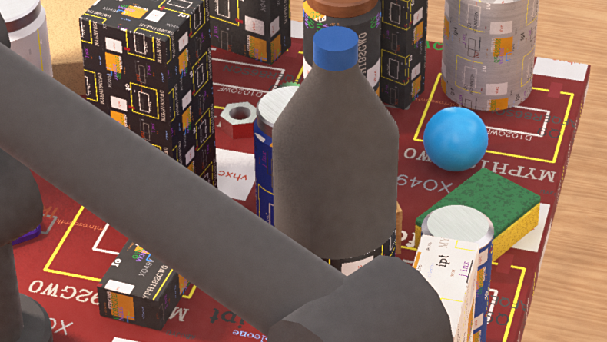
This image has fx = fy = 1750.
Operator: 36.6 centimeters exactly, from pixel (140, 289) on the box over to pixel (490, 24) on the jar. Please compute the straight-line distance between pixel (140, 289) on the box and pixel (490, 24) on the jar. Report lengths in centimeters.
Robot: 36.6 centimeters.
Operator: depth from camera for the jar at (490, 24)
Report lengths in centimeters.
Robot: 139.4 centimeters.
